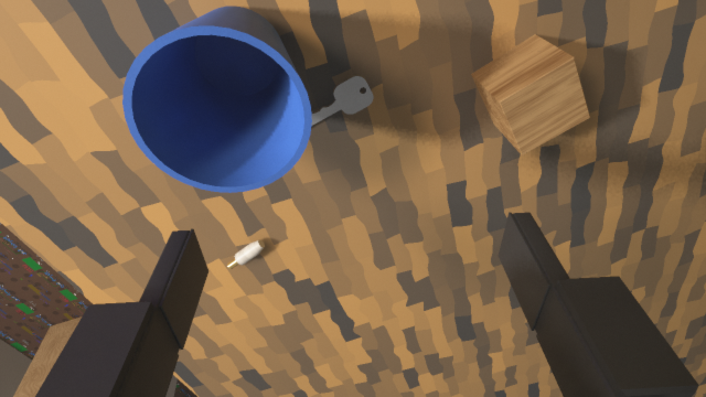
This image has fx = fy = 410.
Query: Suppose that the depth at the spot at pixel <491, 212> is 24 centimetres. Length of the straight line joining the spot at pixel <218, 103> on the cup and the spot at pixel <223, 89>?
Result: 0.9 centimetres.
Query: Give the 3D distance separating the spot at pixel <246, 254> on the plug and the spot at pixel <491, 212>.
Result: 14.1 centimetres.
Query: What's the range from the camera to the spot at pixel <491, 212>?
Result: 24 centimetres.
